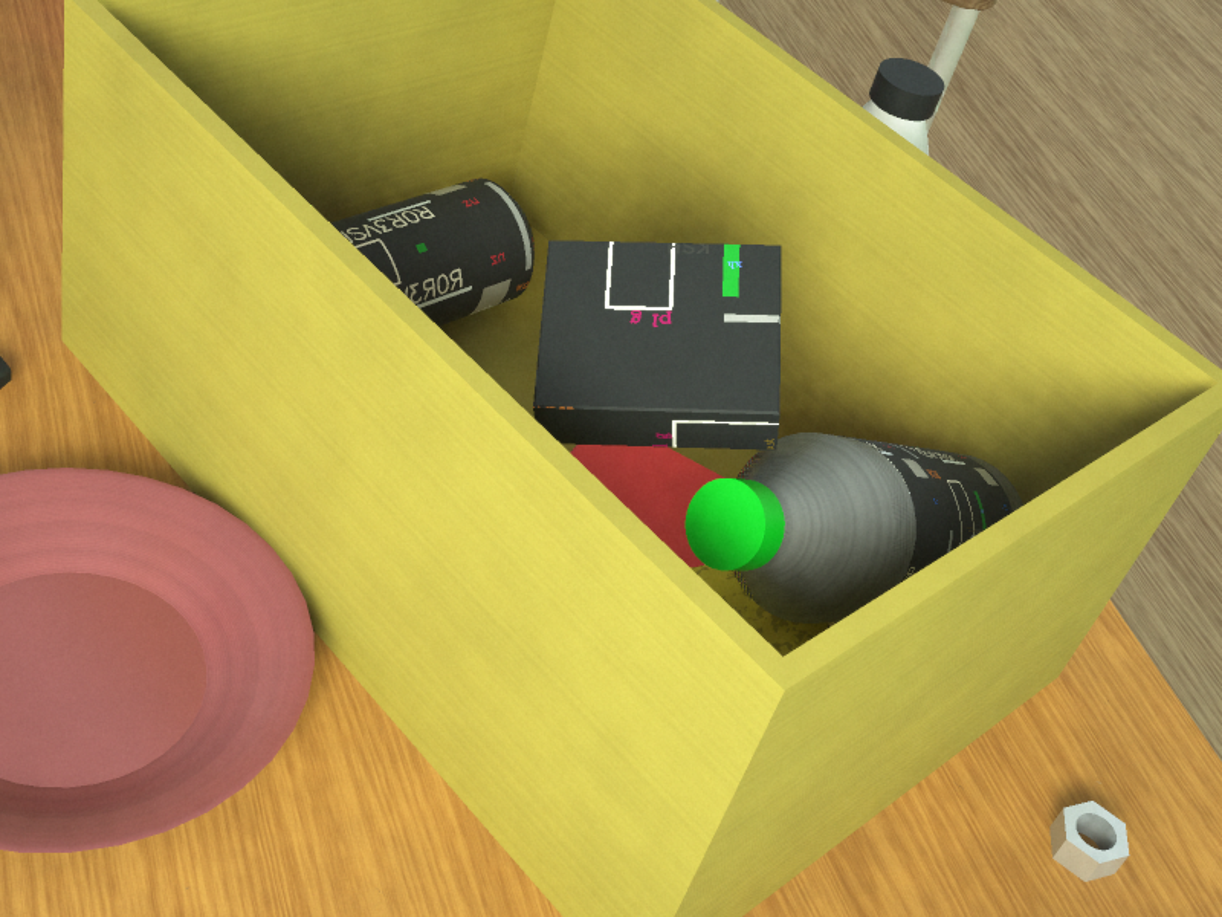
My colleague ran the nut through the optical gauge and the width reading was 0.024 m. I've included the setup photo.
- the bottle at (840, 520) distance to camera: 0.465 m
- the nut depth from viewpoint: 0.551 m
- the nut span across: 0.024 m
